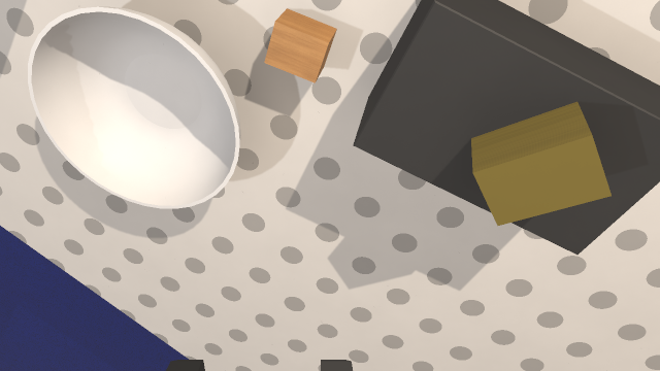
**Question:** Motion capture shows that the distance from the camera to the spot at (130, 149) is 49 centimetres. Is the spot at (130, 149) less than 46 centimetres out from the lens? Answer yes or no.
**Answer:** No

